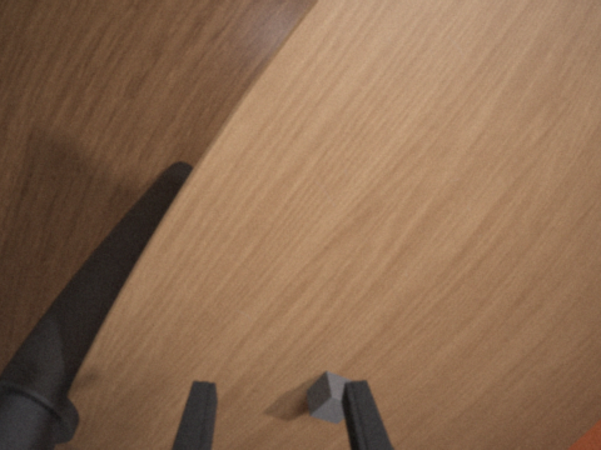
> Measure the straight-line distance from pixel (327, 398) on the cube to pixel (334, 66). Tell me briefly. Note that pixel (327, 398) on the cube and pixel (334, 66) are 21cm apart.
It's 21cm.
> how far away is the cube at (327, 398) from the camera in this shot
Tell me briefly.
23.3cm.
